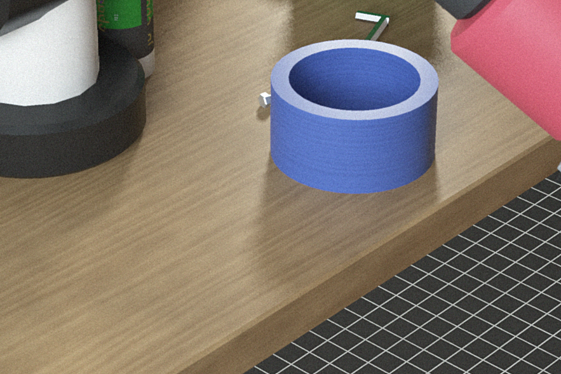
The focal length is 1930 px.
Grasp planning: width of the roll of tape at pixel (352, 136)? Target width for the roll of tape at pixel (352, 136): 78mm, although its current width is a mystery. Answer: 94mm
